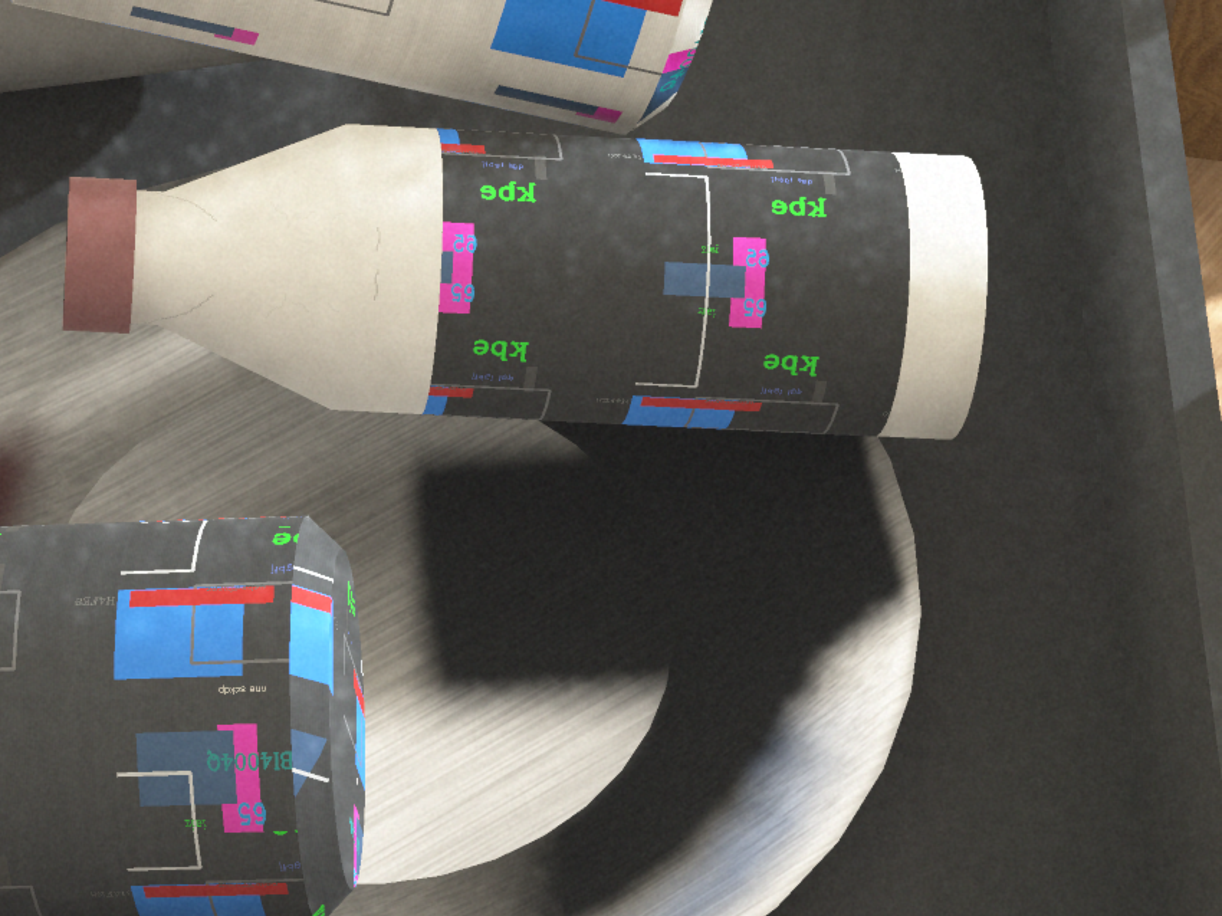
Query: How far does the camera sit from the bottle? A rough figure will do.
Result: Looks like 84 cm.
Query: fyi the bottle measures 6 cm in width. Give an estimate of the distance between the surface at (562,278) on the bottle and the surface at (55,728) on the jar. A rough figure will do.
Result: It comes to 16 cm.
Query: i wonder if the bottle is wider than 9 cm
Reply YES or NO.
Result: NO
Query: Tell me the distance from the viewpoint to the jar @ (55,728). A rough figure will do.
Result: The camera is 83 cm from the jar @ (55,728).
